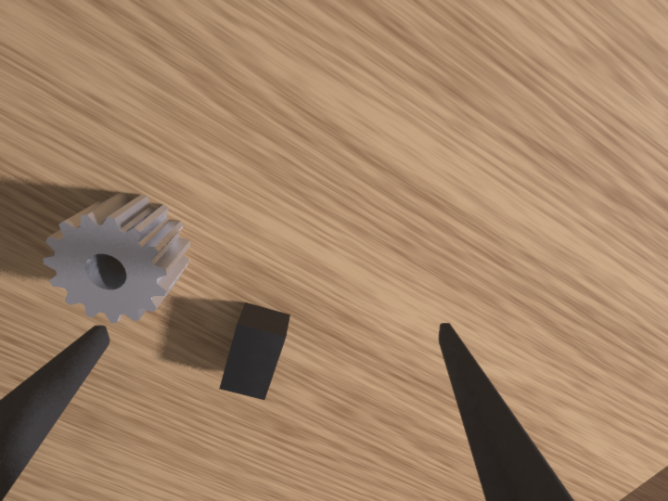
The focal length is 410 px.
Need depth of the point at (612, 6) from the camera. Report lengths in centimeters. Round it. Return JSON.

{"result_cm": 12}

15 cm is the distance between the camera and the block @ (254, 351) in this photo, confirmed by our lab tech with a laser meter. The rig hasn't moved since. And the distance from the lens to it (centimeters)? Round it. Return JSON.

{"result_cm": 15}

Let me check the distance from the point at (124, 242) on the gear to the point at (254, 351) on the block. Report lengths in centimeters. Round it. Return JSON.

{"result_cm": 6}

